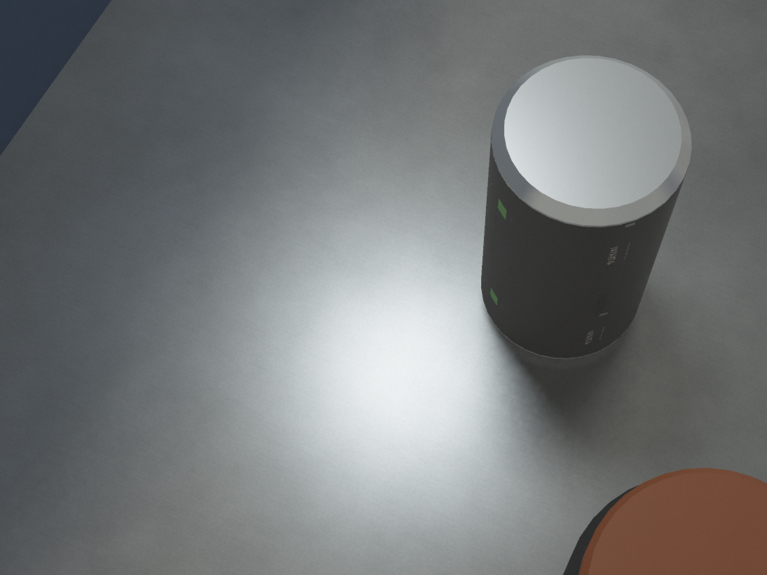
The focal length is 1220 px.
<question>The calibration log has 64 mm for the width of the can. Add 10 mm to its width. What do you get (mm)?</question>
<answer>74 mm</answer>
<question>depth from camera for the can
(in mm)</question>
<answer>386 mm</answer>
